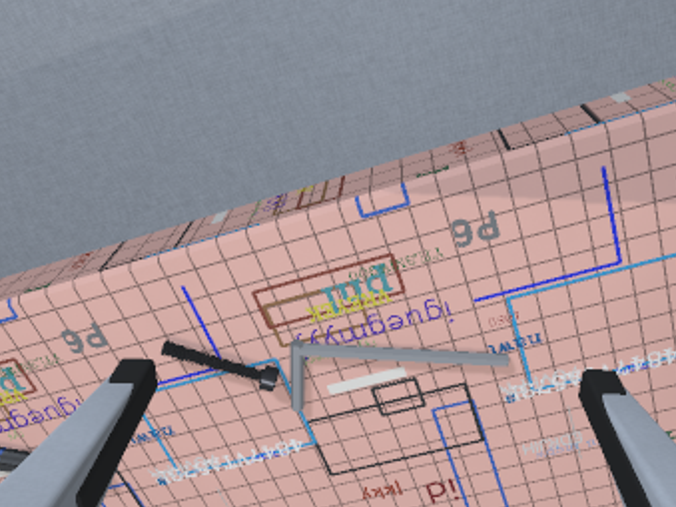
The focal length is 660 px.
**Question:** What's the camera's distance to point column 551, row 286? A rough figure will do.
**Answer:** 0.23 m or so.

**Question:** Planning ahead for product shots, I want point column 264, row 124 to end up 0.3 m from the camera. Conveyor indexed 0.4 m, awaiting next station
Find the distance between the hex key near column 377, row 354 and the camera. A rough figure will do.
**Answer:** Approximately 0.25 m.

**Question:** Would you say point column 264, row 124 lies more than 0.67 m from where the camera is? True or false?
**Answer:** true

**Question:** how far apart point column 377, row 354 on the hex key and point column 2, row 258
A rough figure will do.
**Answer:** Estimated: 0.99 m.

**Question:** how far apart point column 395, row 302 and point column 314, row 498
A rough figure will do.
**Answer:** Roughly 0.1 m.

